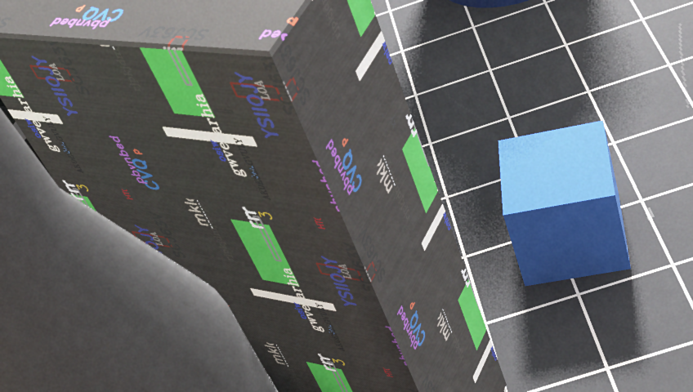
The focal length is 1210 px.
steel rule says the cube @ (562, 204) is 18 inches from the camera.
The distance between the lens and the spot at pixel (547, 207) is 18 inches.
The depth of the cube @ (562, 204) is 18 inches.
